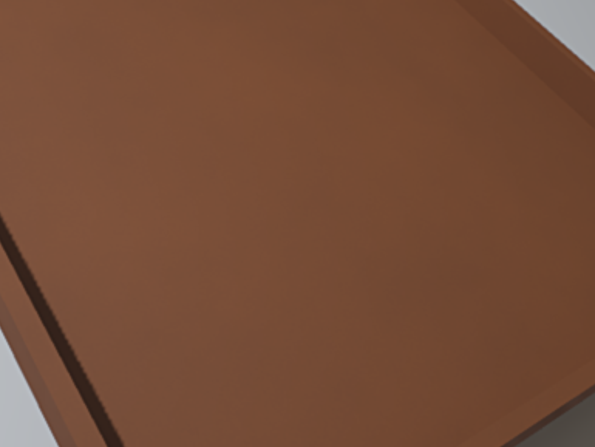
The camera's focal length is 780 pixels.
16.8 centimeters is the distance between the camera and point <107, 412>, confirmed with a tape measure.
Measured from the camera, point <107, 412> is 16.8 centimeters away.
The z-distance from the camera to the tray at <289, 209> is 21.9 centimeters.
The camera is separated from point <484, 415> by 19.1 centimeters.
